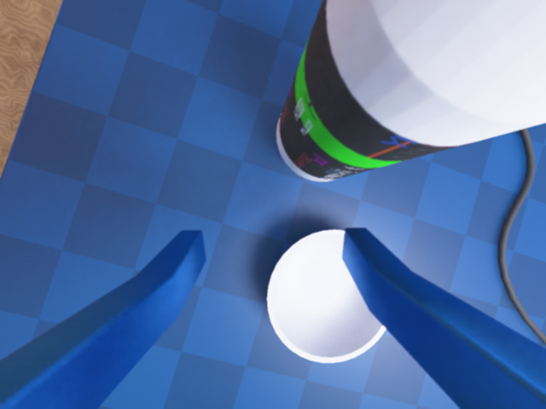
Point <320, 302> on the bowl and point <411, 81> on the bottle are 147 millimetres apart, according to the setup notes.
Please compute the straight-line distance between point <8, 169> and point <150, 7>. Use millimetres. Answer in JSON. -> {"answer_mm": 138}
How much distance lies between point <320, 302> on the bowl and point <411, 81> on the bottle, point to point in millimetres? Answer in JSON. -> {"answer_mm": 147}
